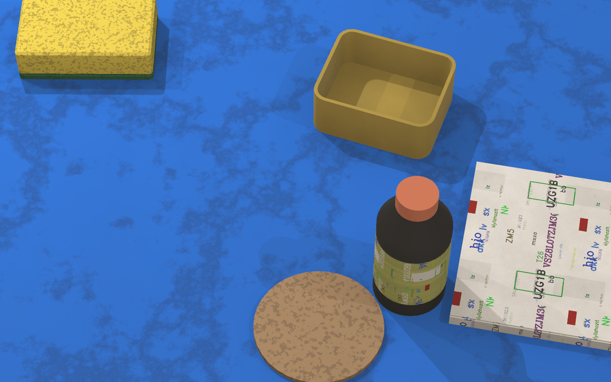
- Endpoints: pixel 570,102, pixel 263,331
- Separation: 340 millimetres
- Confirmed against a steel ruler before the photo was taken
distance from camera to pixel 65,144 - 1371 millimetres
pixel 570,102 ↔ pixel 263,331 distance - 340 millimetres
